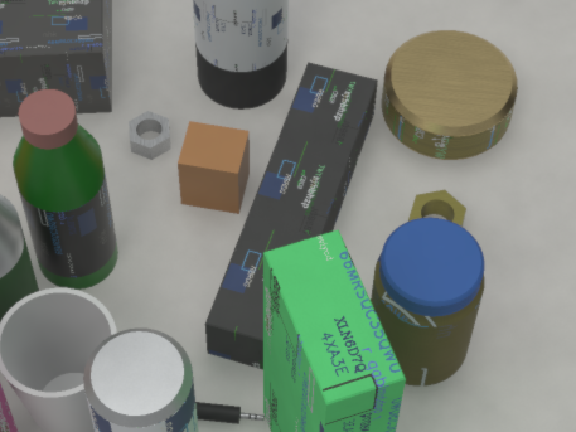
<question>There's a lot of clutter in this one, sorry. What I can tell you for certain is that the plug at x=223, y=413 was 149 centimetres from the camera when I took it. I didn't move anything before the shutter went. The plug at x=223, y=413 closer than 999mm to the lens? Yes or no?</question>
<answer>No</answer>
